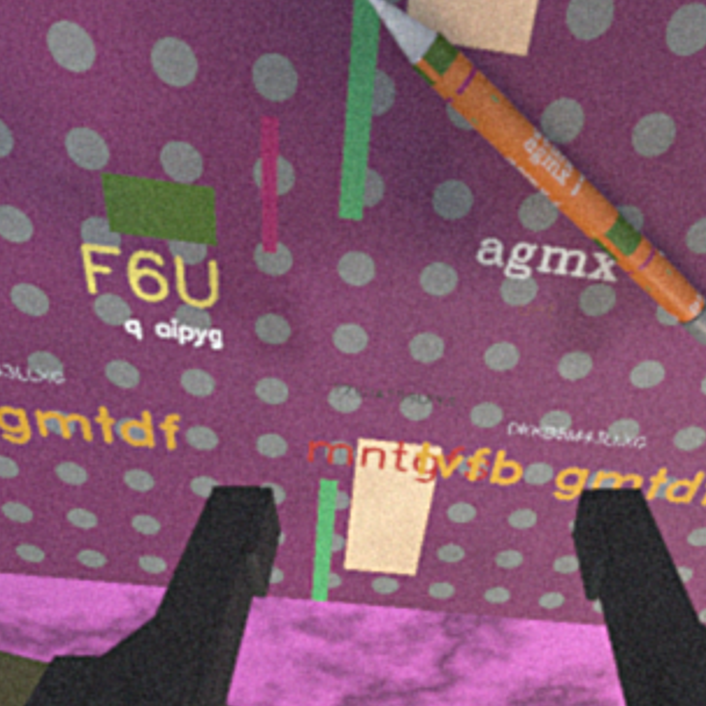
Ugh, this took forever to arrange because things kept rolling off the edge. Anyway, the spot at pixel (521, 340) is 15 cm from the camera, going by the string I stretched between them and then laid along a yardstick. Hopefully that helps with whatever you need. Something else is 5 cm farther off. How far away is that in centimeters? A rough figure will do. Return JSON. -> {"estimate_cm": 20}
